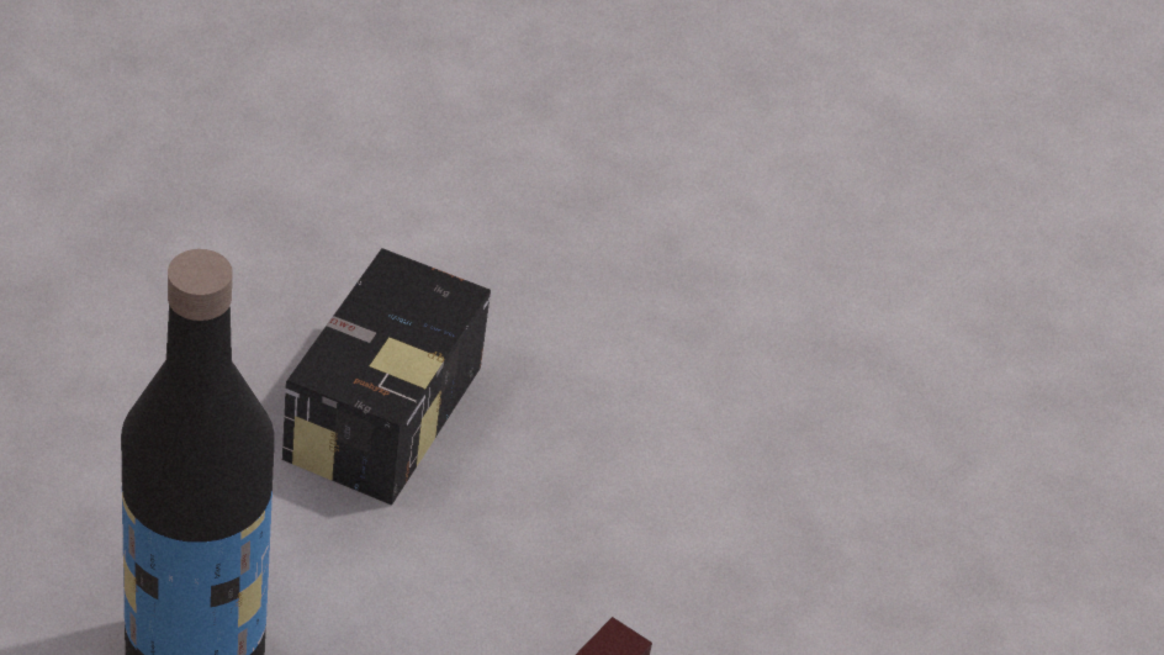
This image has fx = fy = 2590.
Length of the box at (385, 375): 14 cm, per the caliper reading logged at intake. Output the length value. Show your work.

Real size ≈ 14.0 cm (from the question)
There's nothing to calculate: the length is 14.0 cm.
